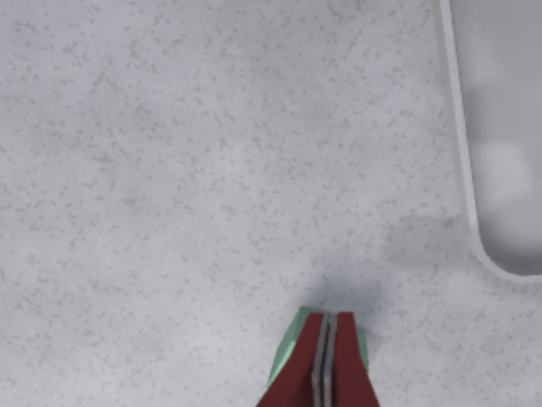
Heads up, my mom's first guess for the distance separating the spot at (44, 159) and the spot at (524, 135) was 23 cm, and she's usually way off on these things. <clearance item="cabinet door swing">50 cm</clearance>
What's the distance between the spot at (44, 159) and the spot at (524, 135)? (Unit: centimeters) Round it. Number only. 25
